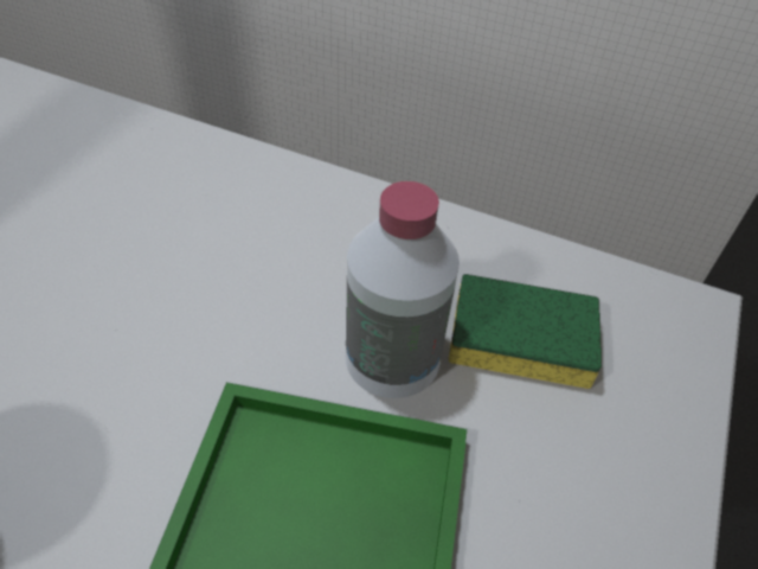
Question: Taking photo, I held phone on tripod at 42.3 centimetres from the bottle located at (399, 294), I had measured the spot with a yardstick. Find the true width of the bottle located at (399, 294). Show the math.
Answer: Distance from the camera = 42.3 cm (your figure)
Endpoints: (347, 288), (454, 291)
Span in pixels = √((454 − 347)² + (291 − 288)²) = 107 px
Focal length ≈ 670 px
Real span = distance from the camera × span in pixels / focal length = 42.3 × 107 / 670 = 6.8 cm
